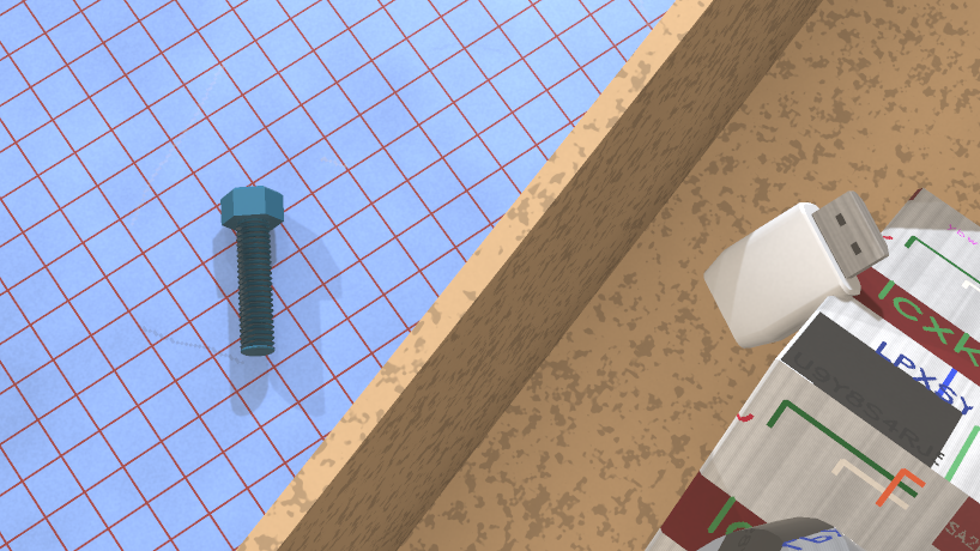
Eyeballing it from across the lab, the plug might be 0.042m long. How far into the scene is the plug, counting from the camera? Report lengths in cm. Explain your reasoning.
Actual size ~ 3.4 cm
Opposite edges: (722, 312), (874, 221)
Size in the image = sqrt((874 - 722)**2 + (312 - 221)**2) = 177 px
Focal length ~ 2070 px
Distance from the camera = focal length * actual size / size in the image = 2070 * 3.4 / 177 = 39.8 cm
